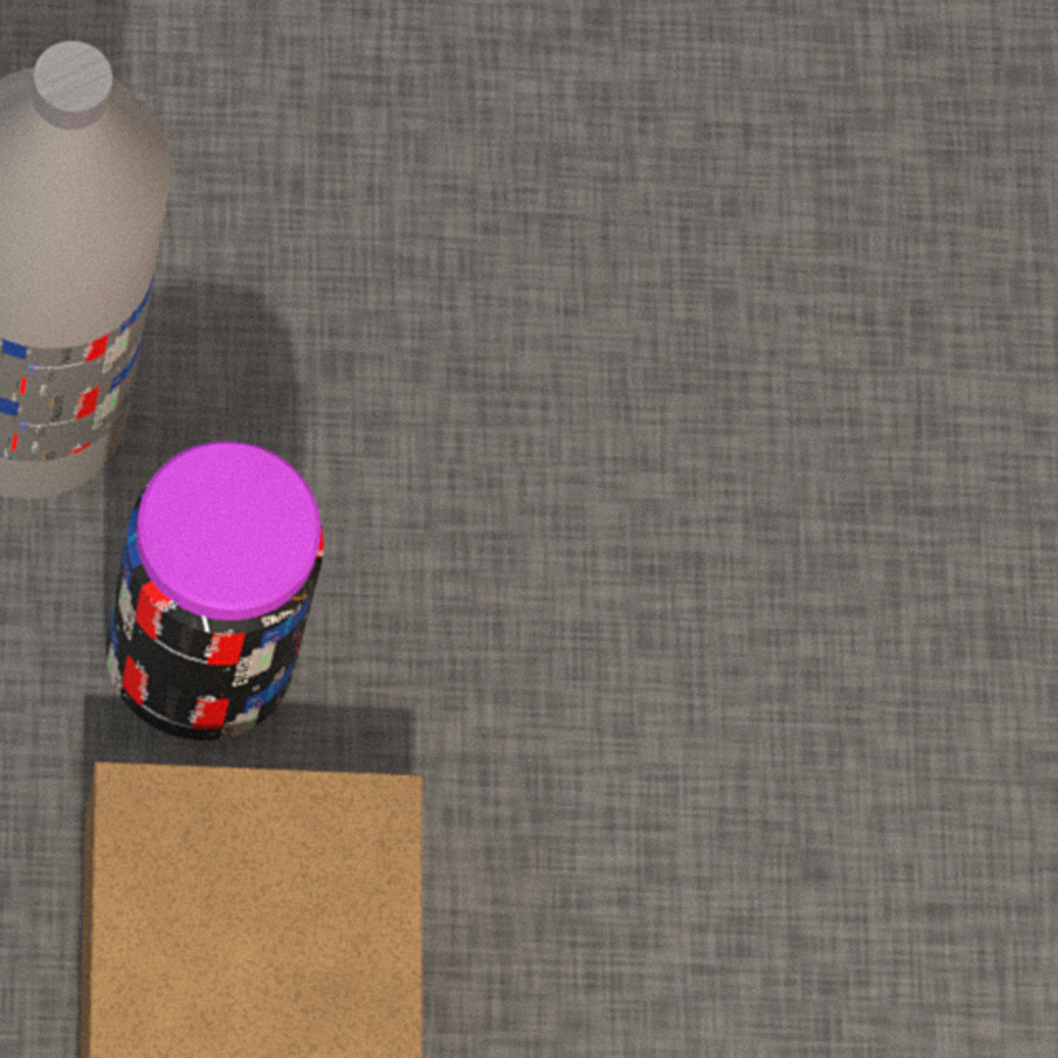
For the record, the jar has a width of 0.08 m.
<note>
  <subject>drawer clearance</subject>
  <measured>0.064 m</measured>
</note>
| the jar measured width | 0.08 m |
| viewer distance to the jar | 2.76 m |
